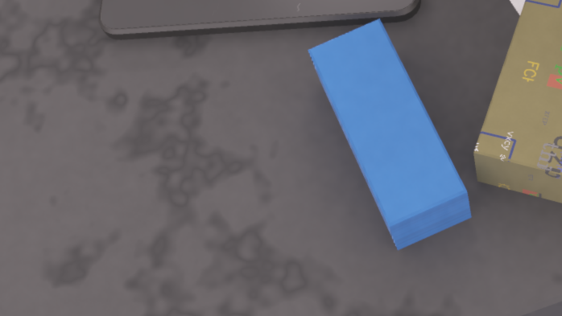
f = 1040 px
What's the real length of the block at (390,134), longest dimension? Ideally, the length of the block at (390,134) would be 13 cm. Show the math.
Distance from the camera ≈ 42.3 cm
Edge pixels: (346, 33), (437, 232)
Apparent span = √((437 - 346)² + (232 - 33)²) = 219 px
Actual span = distance from the camera · apparent span / focal length = 42.3 · 219 / 1040 = 8.9 cm
